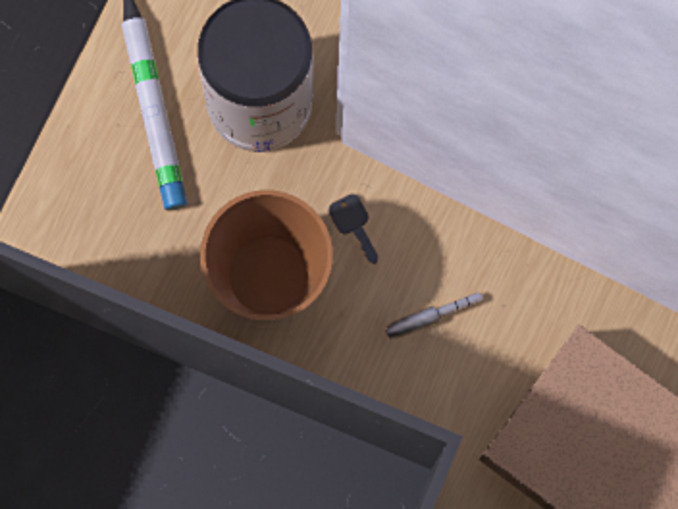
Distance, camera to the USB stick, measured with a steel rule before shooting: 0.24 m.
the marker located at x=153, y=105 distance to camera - 1.38 m
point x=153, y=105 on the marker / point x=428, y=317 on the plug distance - 0.21 m
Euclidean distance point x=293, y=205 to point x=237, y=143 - 0.08 m
